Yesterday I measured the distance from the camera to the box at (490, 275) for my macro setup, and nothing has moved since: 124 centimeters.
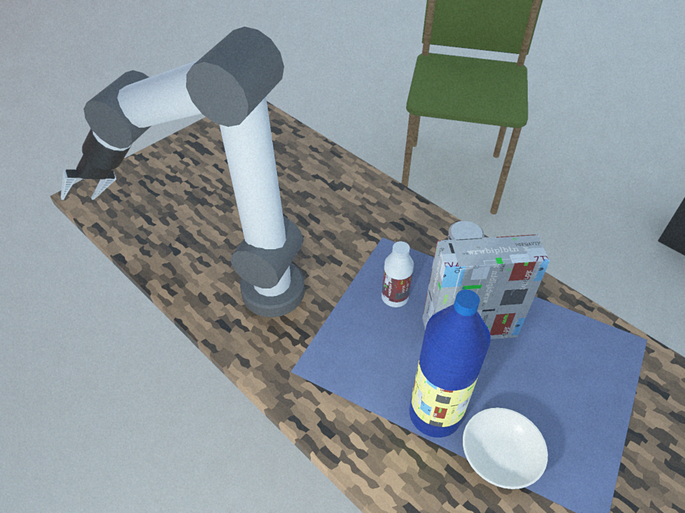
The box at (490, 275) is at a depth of 124 centimeters.
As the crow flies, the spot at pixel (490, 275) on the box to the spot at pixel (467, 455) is 38 centimeters.
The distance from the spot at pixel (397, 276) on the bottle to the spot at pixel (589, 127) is 298 centimeters.
